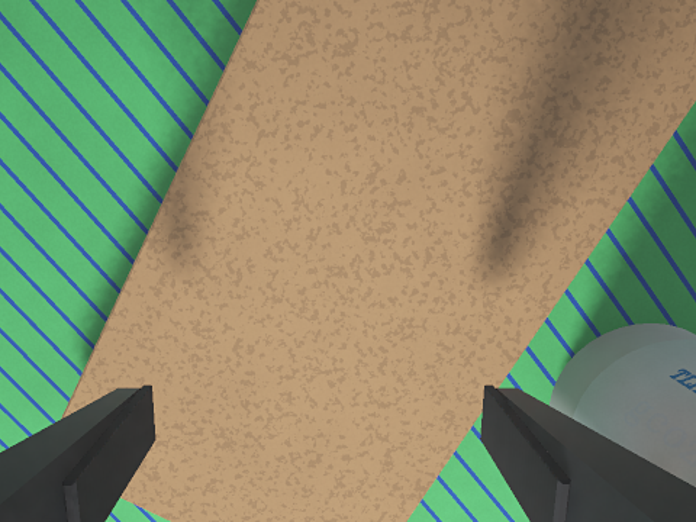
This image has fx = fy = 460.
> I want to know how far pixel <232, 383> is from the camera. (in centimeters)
12.9
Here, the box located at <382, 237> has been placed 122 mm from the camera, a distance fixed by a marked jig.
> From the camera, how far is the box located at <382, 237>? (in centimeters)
12.2
